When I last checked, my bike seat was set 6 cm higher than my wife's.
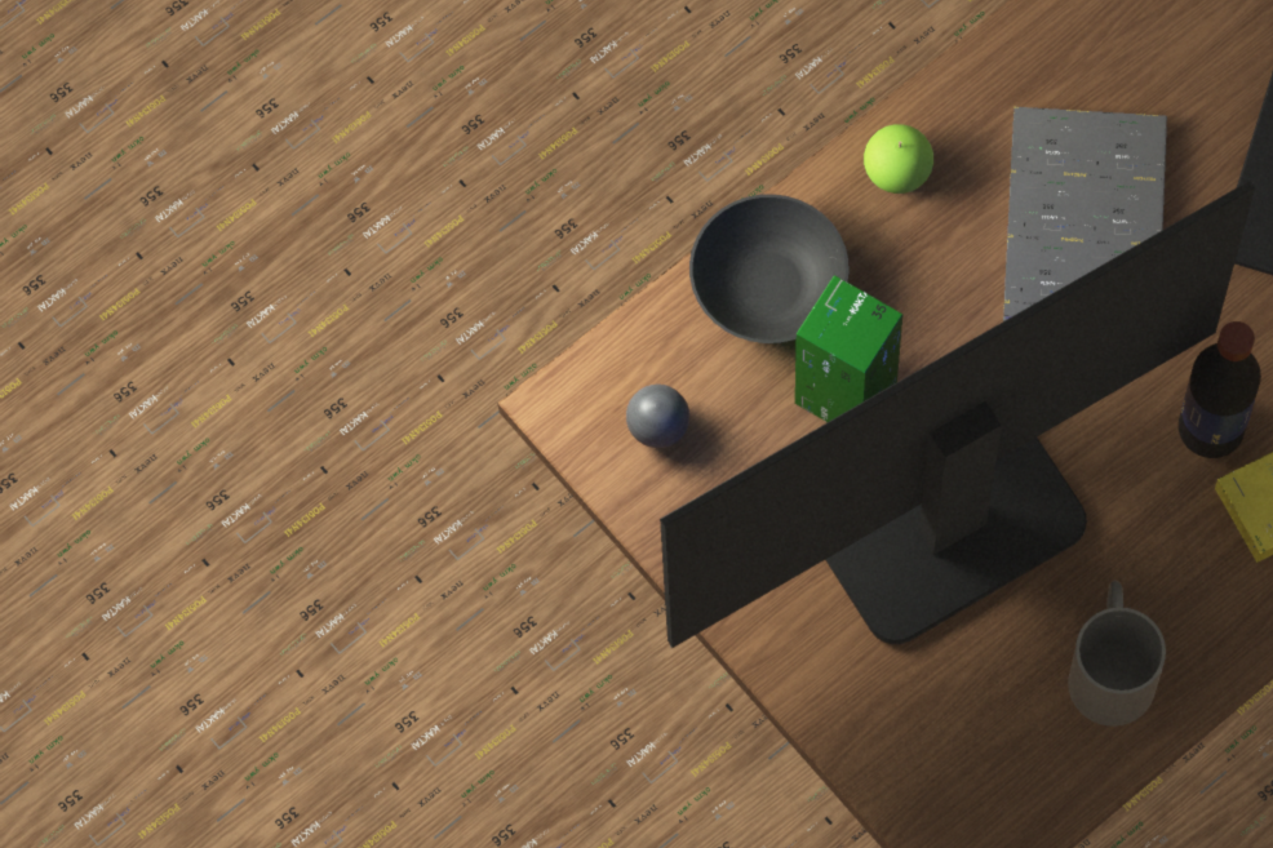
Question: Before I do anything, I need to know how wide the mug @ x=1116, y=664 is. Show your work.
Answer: Distance: about 409.1 cm
Edges: (1077, 643), (1161, 668)
Apparent span = sqrt((1161 - 1077)^2 + (668 - 643)^2) = 88 px
Focal length: about 4680 px
Actual span = distance * apparent span / focal length = 409.1 * 88 / 4680 = 7.7 cm
